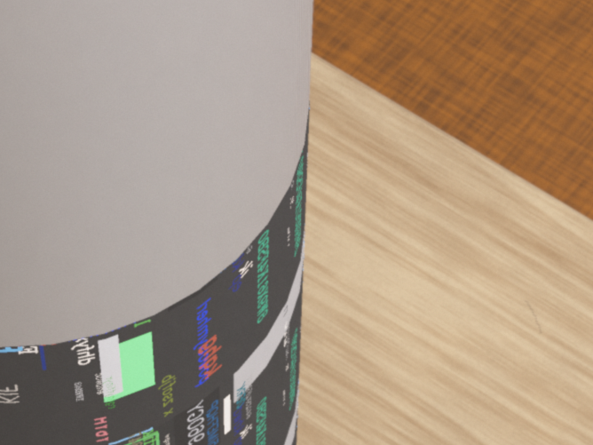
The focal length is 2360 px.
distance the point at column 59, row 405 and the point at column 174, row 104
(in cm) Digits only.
6.9
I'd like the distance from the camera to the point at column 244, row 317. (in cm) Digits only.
36.1
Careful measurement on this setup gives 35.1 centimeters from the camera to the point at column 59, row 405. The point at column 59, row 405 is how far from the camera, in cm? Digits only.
35.1
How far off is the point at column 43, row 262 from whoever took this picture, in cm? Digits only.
31.8
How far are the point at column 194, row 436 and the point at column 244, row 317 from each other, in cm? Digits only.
2.7
